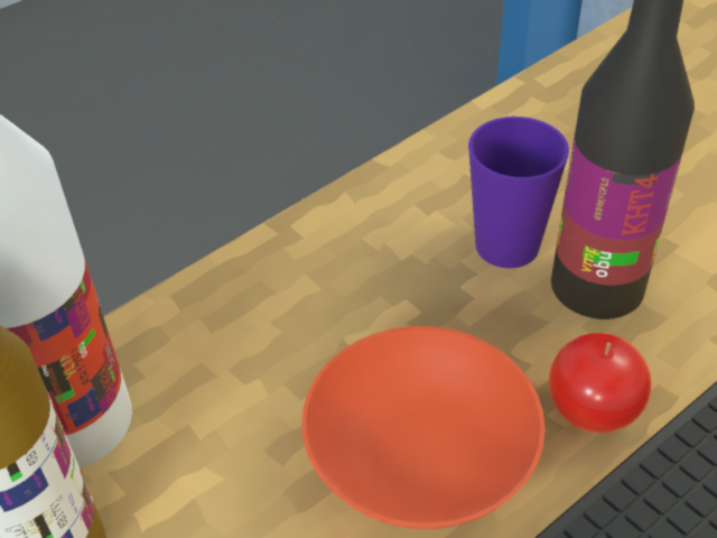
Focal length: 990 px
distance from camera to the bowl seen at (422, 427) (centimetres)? Approximately 71.6 cm
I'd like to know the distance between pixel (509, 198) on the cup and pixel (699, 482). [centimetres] Approximately 24.6 cm
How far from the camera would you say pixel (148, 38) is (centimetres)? Approximately 262.1 cm
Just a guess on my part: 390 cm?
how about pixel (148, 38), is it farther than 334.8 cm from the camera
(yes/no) No
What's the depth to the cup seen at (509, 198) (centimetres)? Approximately 76.1 cm
